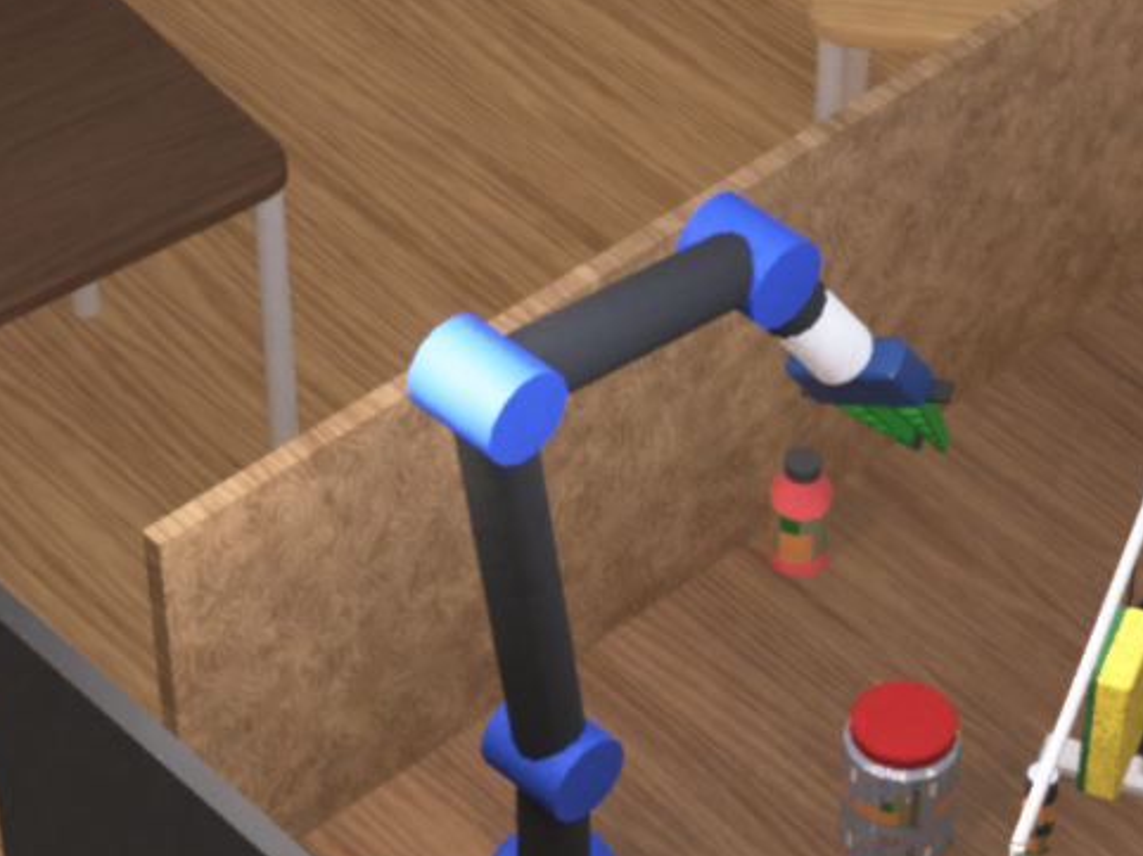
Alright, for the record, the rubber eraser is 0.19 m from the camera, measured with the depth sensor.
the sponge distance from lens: 2.86 m
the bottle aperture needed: 0.04 m
